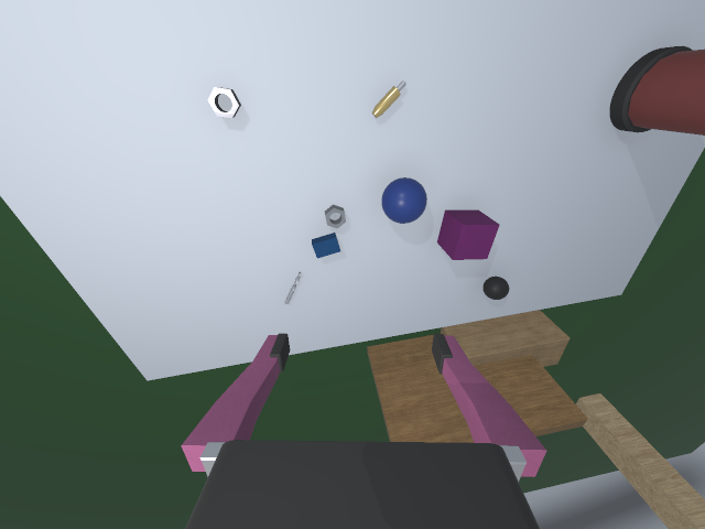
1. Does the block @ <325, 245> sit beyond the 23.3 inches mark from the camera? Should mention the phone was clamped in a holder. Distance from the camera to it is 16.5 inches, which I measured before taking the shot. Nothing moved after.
No.
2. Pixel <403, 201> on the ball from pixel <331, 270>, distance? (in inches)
6.9 inches
